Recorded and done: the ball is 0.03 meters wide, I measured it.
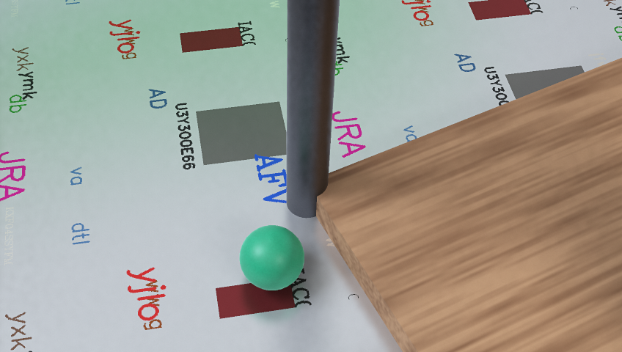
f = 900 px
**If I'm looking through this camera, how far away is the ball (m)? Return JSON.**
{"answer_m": 0.417}

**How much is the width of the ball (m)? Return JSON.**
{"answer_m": 0.03}

